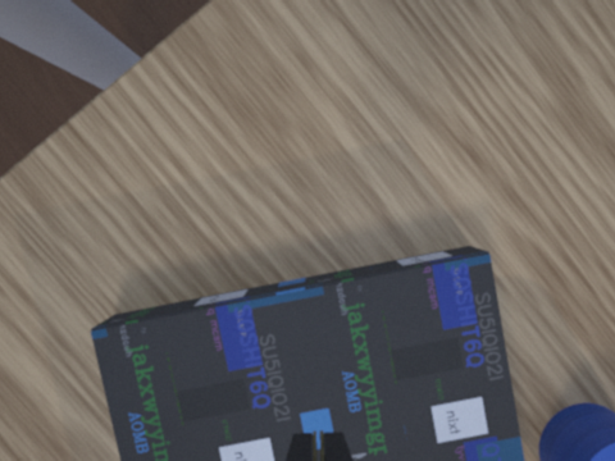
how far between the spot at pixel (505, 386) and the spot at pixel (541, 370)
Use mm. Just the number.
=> 44
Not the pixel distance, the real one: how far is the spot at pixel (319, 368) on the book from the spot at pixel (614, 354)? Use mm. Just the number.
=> 166
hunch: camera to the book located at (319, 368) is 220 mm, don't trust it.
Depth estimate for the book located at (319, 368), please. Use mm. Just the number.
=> 236
